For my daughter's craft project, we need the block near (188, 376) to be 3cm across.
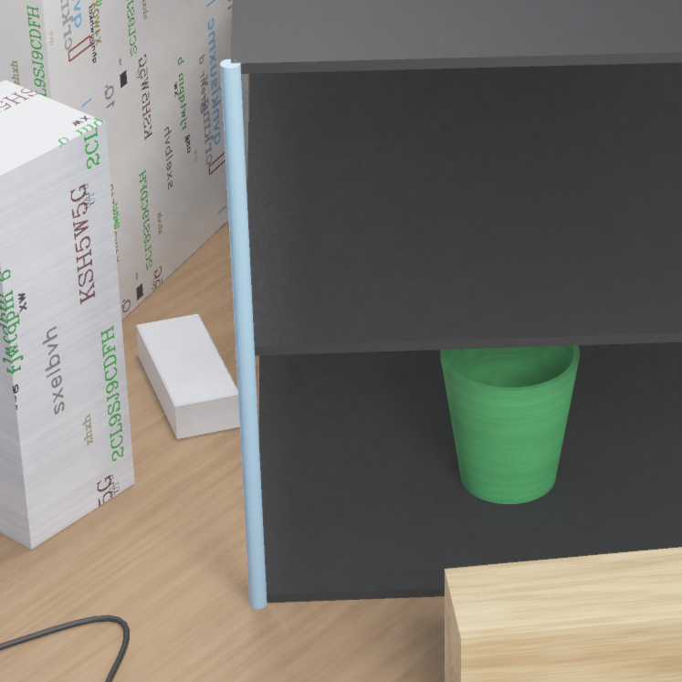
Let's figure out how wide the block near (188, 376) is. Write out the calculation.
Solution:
Depth ≈ 141.9 cm
Opposite edges: (155, 391), (222, 360)
Size in pixels = √((222 - 155)² + (391 - 360)²) = 74 px
Focal length ≈ 2620 px
True size = depth · size in pixels / focal length = 141.9 · 74 / 2620 = 4.0 cm
